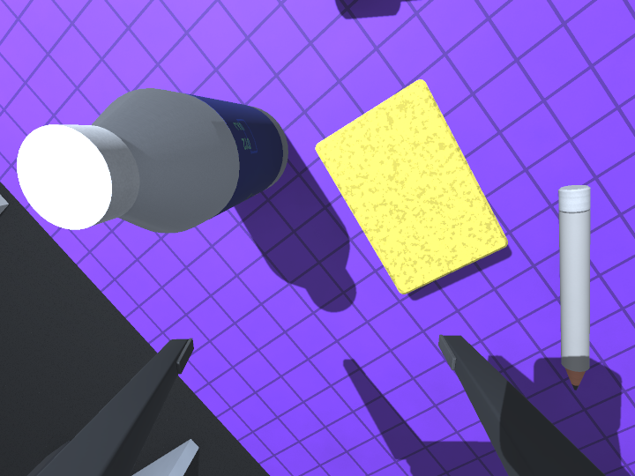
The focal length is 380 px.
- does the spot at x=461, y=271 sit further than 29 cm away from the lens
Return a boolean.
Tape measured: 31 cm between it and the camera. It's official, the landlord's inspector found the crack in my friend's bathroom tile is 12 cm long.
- True
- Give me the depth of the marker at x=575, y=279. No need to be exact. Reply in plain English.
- Along the camera's viewing axis, the marker at x=575, y=279 is 28 cm out.
